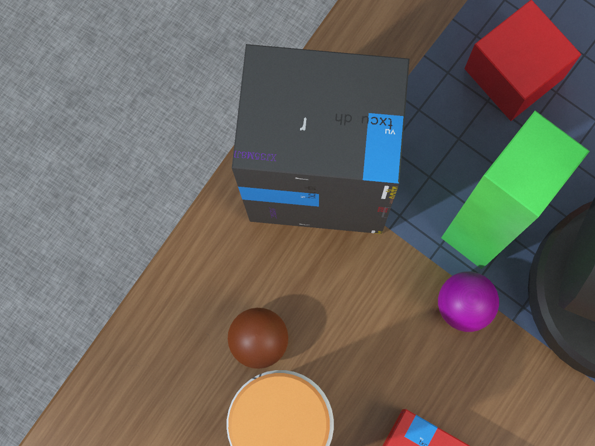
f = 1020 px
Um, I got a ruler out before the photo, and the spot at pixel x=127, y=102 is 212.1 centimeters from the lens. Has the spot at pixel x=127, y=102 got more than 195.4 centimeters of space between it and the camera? Yes.
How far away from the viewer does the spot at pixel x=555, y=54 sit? 90.7 centimeters.
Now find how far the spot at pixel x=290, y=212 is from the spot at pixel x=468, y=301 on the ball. 17.2 centimeters.
